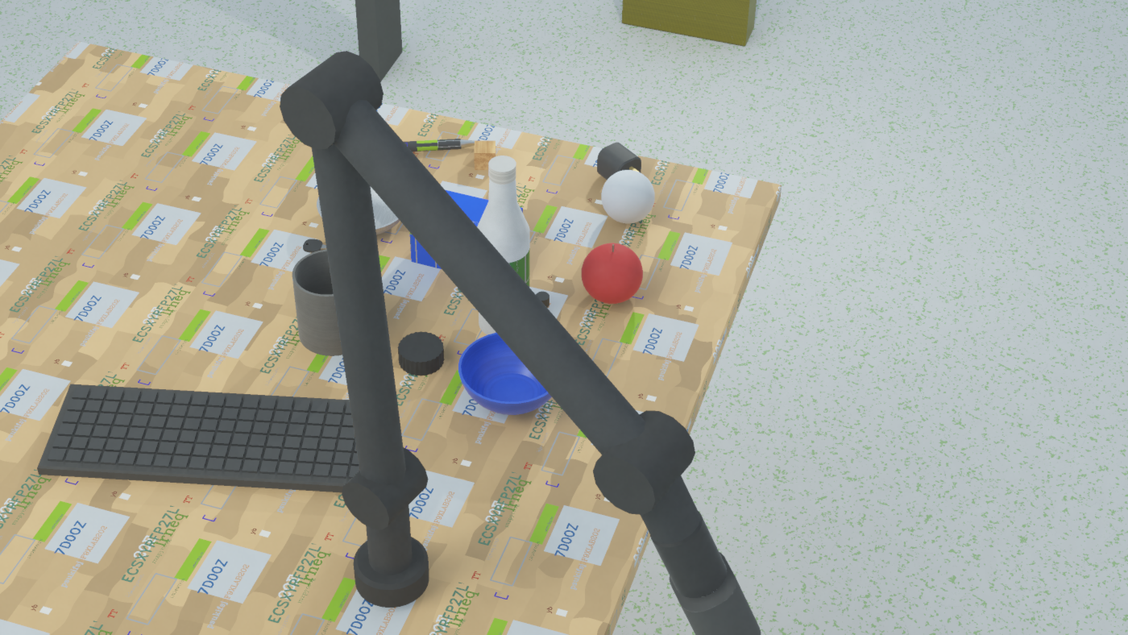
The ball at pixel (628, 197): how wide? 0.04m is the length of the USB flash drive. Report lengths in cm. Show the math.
Distance from the camera ~ 221.4 cm
Endpoints: (602, 196), (654, 196)
Apparent size = 654 - 602 = 52 px
Focal length ~ 1790 px
Real size = distance from the camera * apparent size / focal length = 221.4 * 52 / 1790 = 6.4 cm
